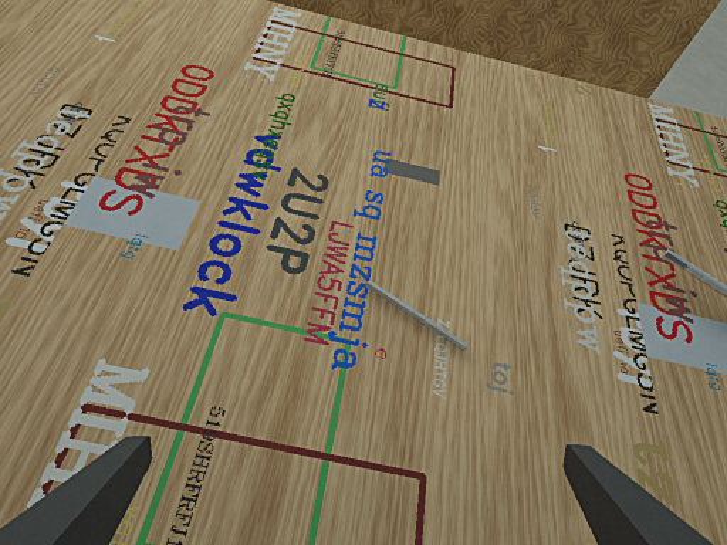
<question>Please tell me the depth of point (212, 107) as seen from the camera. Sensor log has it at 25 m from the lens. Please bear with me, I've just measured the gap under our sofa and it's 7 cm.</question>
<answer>That 25 m doesn't fit this picture. I'd estimate 24.7 cm.</answer>
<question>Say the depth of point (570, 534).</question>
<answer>Maybe 16.5 cm.</answer>
